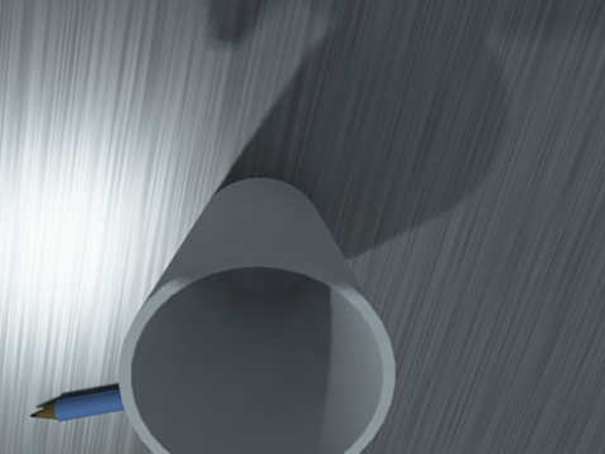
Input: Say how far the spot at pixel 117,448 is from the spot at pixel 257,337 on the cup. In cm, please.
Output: 9.9 centimeters
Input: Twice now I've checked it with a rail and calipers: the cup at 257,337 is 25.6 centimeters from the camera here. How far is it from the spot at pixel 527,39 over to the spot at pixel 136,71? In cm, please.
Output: 14.4 centimeters
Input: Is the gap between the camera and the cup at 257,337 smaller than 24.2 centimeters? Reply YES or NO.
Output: NO
